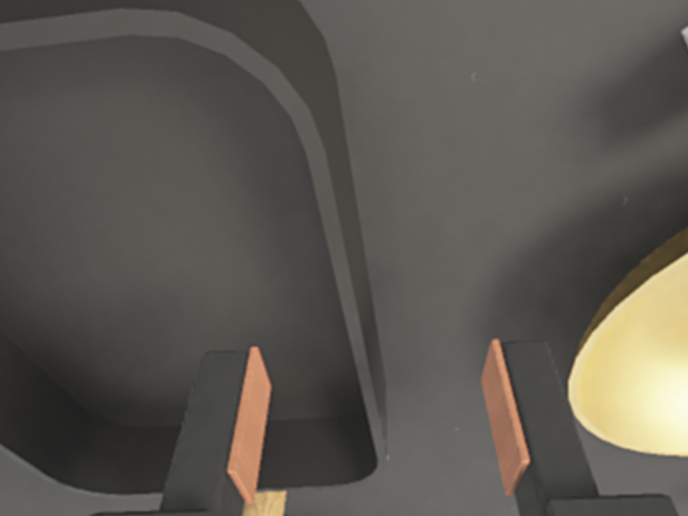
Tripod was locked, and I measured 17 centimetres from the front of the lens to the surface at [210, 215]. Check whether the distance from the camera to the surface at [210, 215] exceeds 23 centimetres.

no

